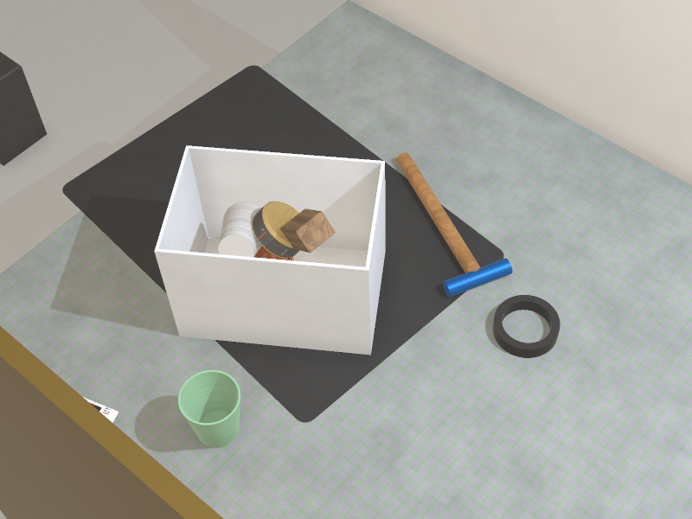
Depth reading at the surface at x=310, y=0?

~3.09 m

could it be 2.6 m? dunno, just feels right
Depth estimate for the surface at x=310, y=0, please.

~3.09 m

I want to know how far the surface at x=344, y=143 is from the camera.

~1.87 m

